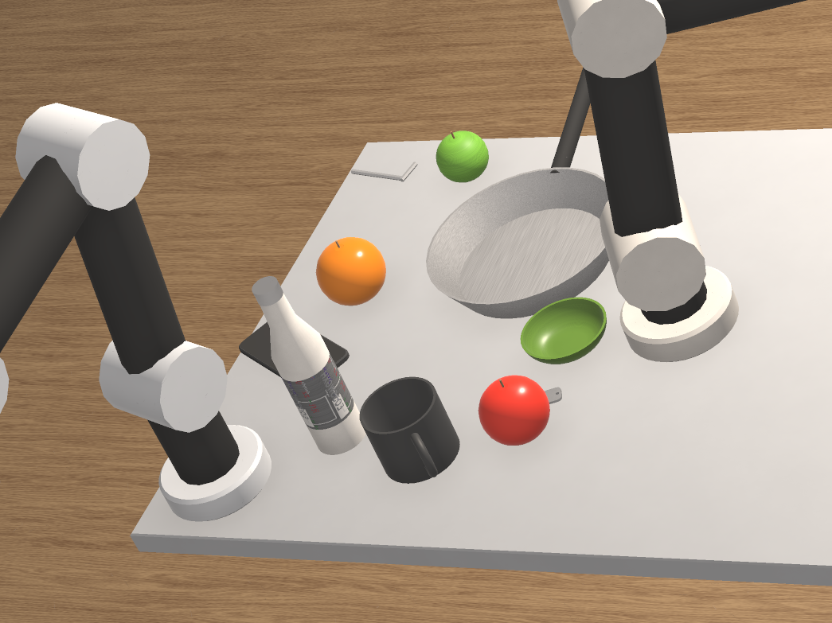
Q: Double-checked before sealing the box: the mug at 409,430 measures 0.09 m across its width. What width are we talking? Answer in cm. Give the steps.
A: Actual size = 9.0 cm (given)
So the width is 9.0 cm.
